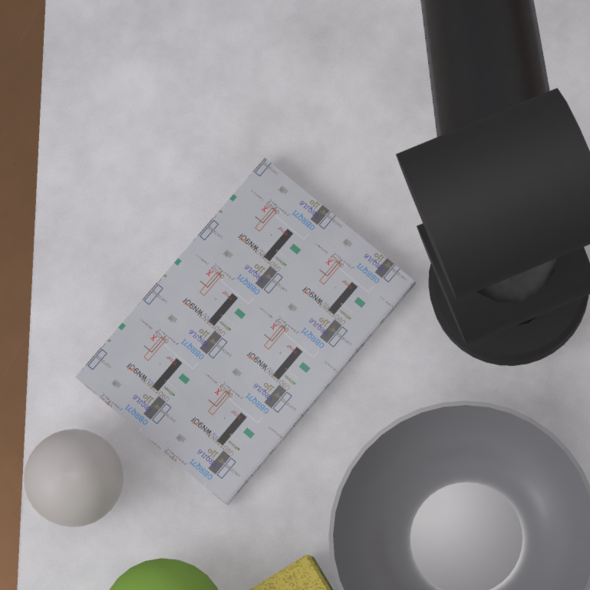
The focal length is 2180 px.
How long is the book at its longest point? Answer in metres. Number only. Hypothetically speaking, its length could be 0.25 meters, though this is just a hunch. 0.2
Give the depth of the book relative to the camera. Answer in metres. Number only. 1.52
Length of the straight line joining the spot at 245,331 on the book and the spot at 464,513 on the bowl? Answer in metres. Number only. 0.2
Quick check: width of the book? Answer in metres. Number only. 0.14
